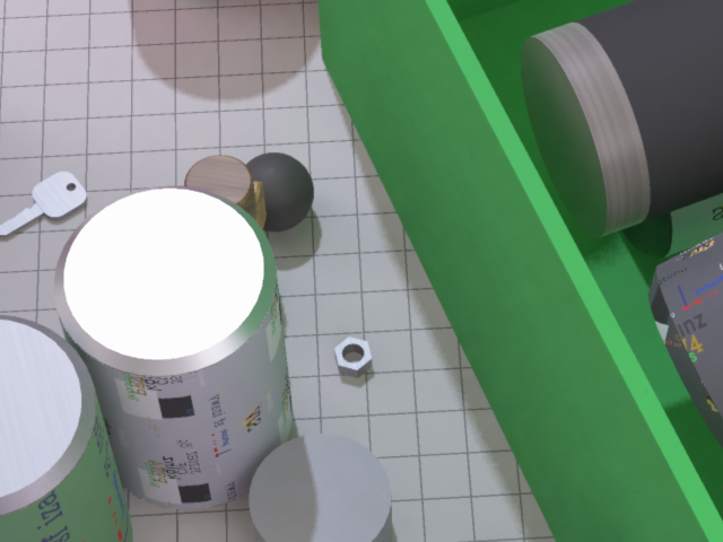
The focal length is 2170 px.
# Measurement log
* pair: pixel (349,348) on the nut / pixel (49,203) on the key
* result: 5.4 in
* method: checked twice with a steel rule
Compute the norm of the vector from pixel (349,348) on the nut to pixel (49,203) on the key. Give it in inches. 5.4
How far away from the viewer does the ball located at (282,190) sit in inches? 32.8
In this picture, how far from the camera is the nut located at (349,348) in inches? 32.5
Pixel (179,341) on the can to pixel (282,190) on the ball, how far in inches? 5.6
